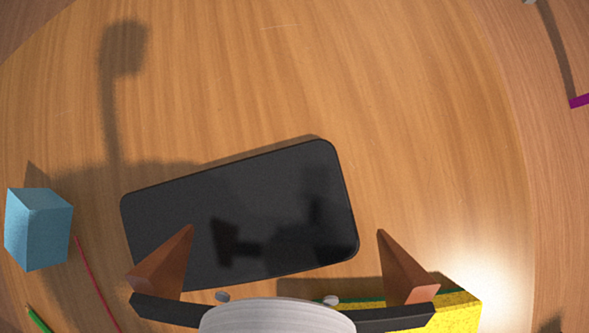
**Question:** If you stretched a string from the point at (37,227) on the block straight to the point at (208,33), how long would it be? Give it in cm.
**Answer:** about 18.9 cm

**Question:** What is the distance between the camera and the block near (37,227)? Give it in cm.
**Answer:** about 13.1 cm

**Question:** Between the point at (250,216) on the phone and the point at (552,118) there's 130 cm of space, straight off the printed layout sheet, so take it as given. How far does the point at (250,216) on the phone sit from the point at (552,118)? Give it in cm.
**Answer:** 130 cm

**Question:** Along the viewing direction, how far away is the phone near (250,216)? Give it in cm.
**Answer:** about 14.6 cm

